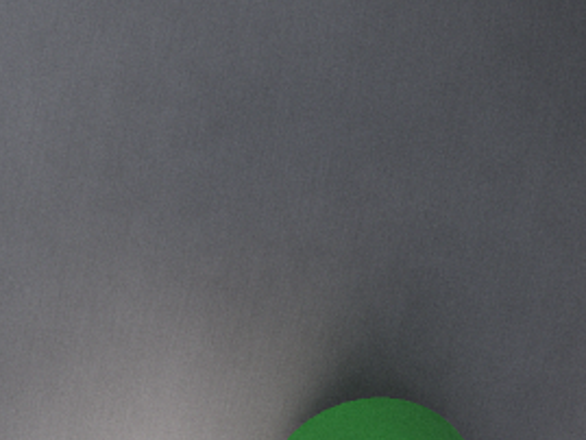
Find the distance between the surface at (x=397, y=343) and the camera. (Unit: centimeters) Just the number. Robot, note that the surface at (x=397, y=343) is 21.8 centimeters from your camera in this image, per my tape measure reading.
21.8
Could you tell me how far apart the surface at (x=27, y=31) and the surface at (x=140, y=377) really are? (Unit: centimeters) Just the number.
13
